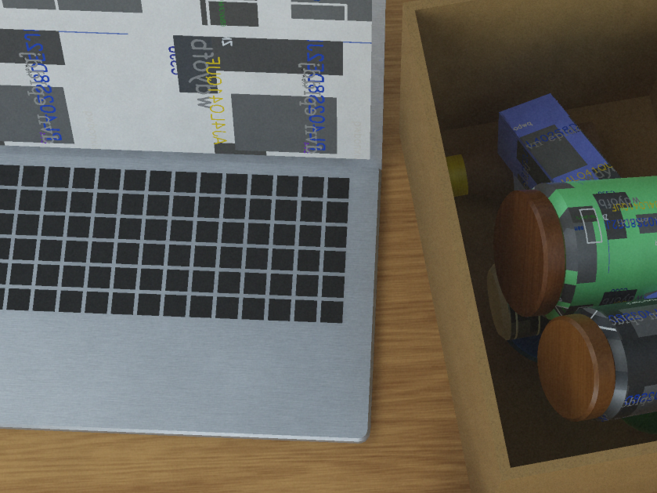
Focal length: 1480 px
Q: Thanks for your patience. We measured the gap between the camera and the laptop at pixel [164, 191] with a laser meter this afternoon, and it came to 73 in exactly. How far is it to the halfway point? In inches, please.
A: That would be 36.5 in.
